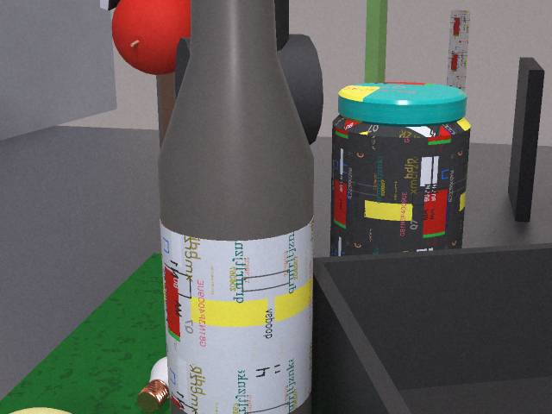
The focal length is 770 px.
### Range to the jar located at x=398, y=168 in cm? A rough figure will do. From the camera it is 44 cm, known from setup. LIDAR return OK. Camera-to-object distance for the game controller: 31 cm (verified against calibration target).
44 cm

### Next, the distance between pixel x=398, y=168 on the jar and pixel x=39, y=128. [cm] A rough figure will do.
roughly 506 cm

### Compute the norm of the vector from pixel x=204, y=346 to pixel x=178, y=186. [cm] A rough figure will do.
roughly 6 cm

